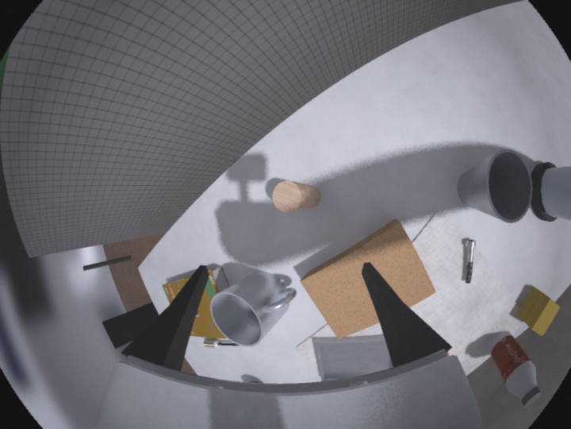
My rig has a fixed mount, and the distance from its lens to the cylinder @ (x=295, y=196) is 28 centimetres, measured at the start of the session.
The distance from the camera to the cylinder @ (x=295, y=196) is 28 centimetres.
